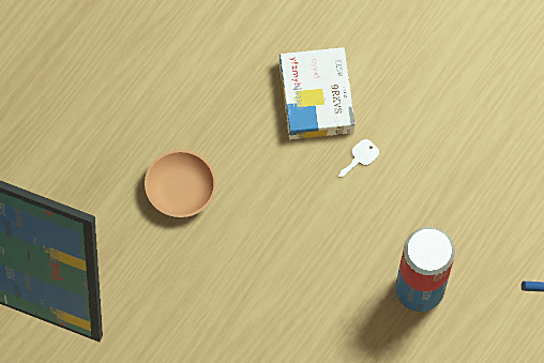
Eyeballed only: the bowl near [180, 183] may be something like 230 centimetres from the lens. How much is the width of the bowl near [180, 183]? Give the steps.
Distance from the camera ~ 337.6 cm
Opposite edges: (145, 183), (215, 183)
Size in the image = 215 - 145 = 70 px
Focal length ~ 3130 px
Physical size = distance from the camera * size in the image / focal length = 337.6 * 70 / 3130 = 7.6 cm
